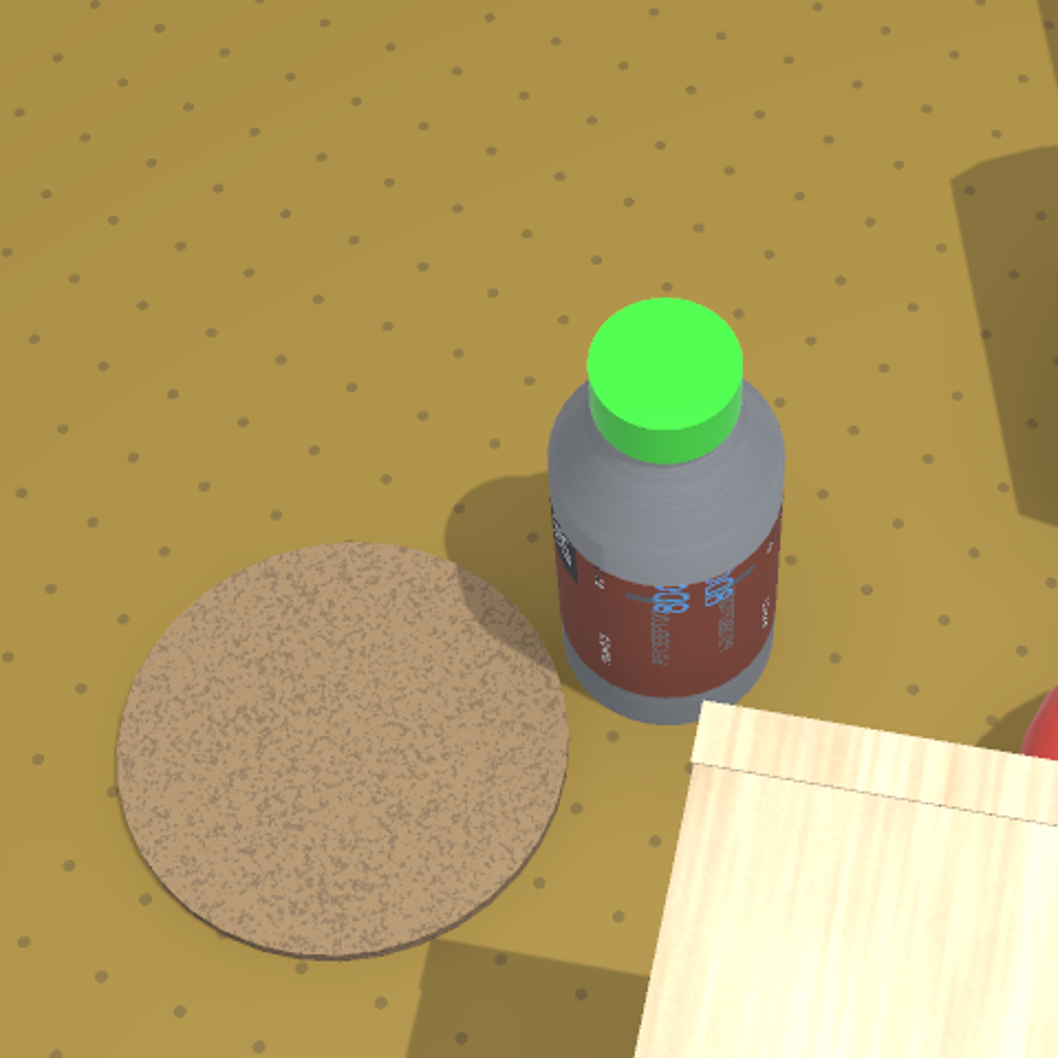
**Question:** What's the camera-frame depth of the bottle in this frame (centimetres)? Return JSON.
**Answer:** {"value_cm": 53.2}

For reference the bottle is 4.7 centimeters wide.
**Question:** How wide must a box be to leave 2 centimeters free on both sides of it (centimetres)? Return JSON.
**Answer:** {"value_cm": 8.7}

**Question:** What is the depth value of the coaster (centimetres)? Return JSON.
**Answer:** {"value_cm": 60.6}

